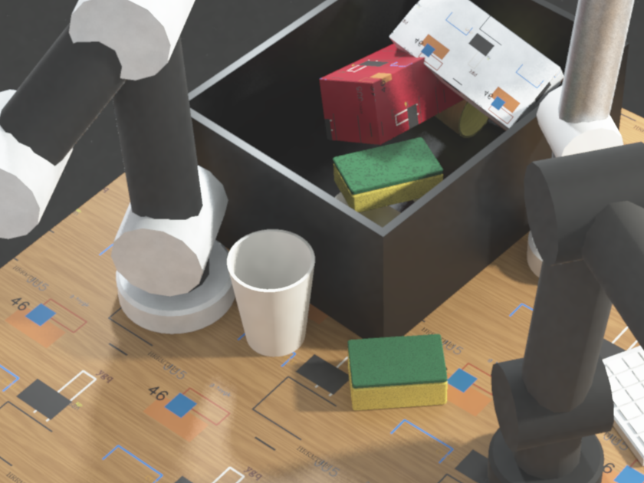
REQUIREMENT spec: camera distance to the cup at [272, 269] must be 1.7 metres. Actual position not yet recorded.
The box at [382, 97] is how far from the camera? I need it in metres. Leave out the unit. 1.97
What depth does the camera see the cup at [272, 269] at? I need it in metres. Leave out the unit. 1.95
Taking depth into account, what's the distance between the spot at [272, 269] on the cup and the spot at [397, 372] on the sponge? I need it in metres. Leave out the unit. 0.18
